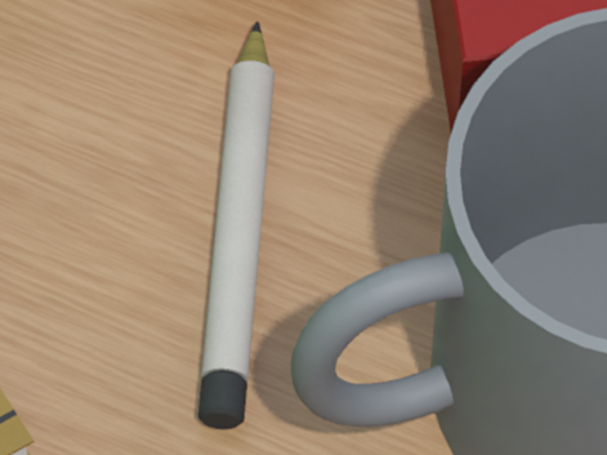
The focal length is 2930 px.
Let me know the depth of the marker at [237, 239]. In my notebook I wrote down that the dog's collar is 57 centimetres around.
70.5 centimetres

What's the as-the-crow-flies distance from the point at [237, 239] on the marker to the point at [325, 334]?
8.7 centimetres

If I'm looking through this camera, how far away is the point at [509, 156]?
66.8 centimetres

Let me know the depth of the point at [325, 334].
62.3 centimetres

